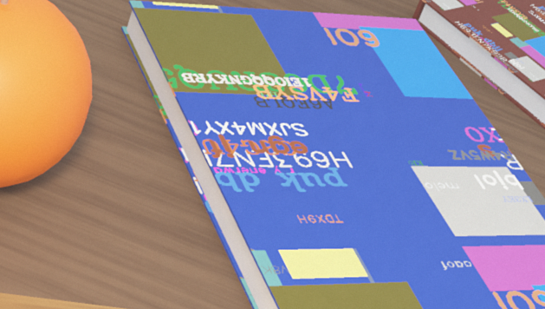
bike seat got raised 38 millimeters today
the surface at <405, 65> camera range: 601 millimeters
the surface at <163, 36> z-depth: 561 millimeters
